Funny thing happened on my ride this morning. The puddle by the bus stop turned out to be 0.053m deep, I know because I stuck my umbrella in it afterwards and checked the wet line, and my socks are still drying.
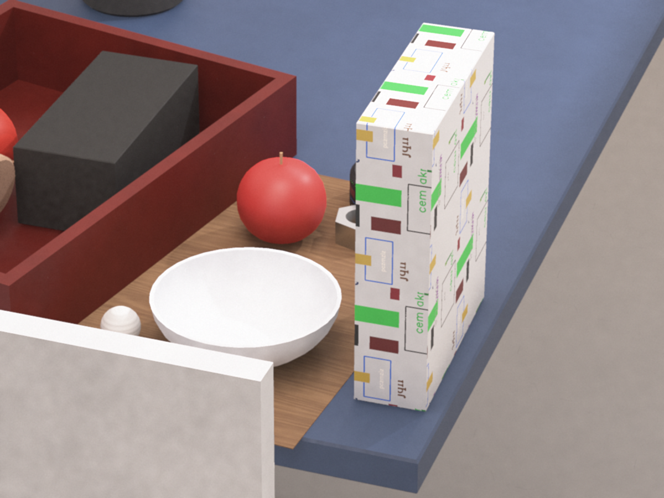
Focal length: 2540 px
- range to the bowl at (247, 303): 2m.
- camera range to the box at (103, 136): 2m.
